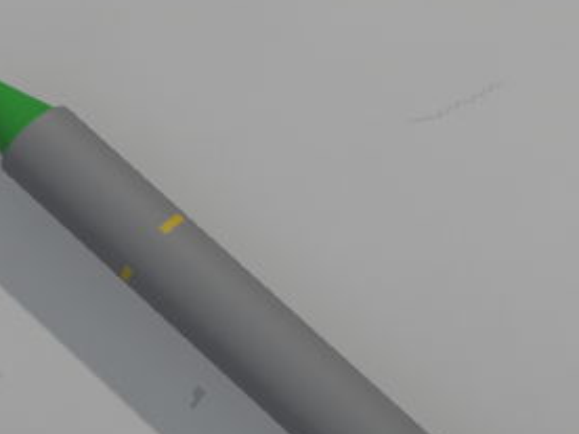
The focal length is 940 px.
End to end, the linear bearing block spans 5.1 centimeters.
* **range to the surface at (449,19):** 13.1 centimeters
